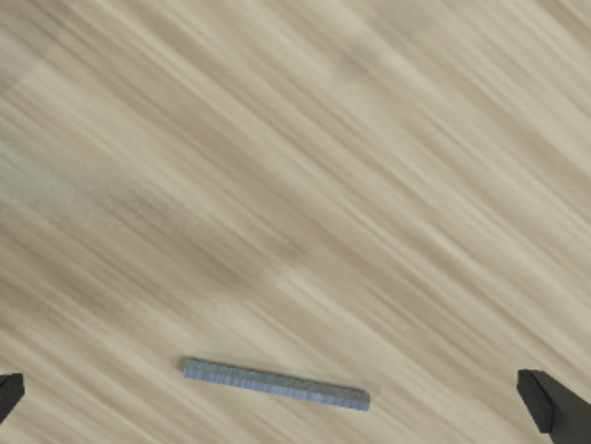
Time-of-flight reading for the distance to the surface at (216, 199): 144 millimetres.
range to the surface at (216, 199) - 144 millimetres
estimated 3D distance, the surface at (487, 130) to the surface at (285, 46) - 47 millimetres
